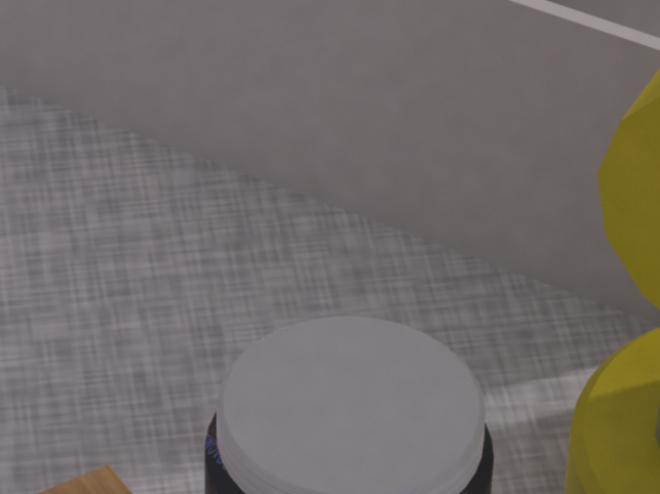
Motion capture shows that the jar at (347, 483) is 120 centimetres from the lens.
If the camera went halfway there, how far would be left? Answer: That would be 60 centimetres.
